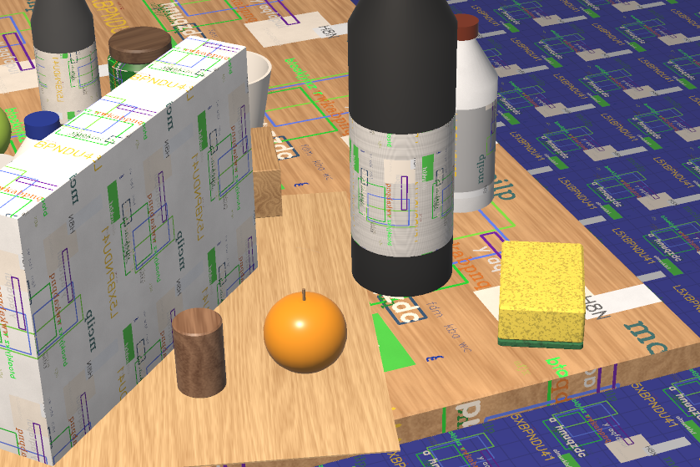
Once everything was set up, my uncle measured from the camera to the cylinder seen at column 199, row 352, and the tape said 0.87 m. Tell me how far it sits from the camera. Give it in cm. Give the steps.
Depth = 87.0 cm (as stated)
There's nothing to calculate: the depth is 87.0 cm.
